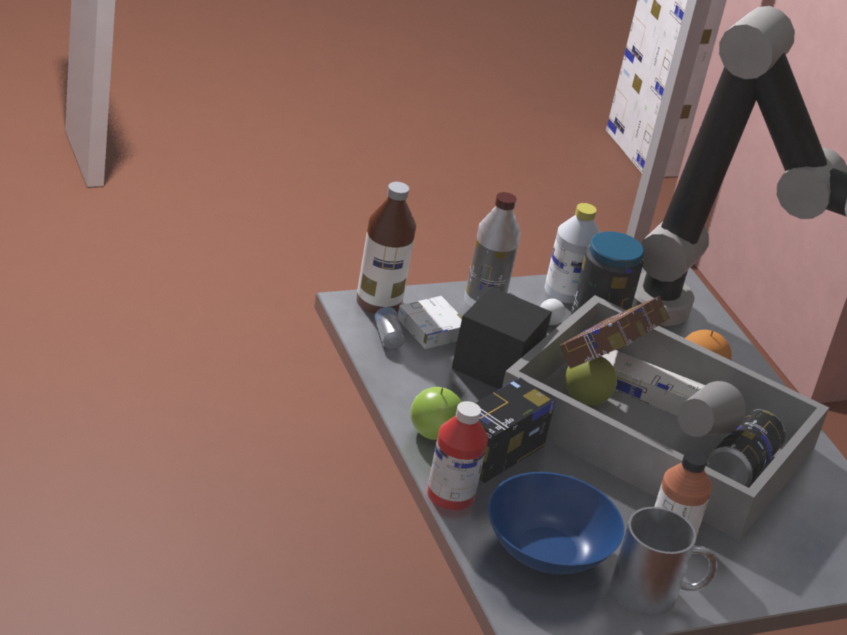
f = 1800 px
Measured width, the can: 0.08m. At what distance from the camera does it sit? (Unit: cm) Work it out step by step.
True size ≈ 8.0 cm, as given
Edges: (731, 432), (767, 463)
Apparent size = √((767 - 731)² + (463 - 432)²) = 48 px
Depth = focal length × true size / apparent size = 1800 × 8.0 / 48 = 300.0 cm
